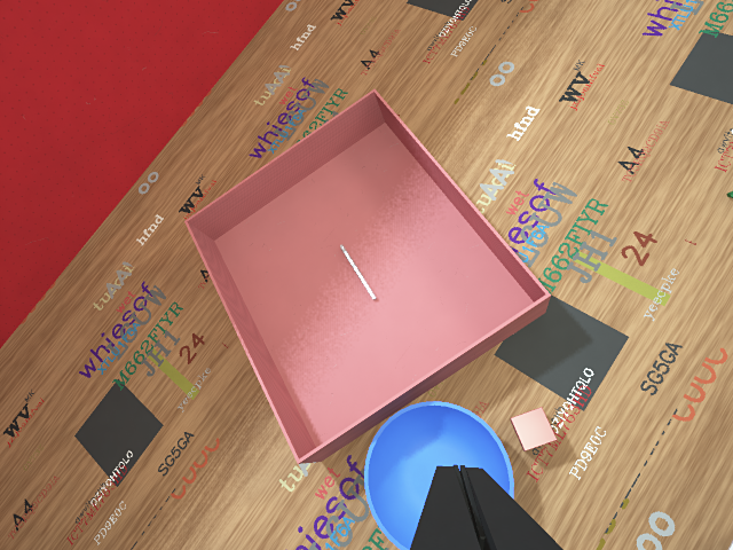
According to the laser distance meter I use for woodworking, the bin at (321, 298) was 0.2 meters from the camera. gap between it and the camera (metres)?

0.2 meters

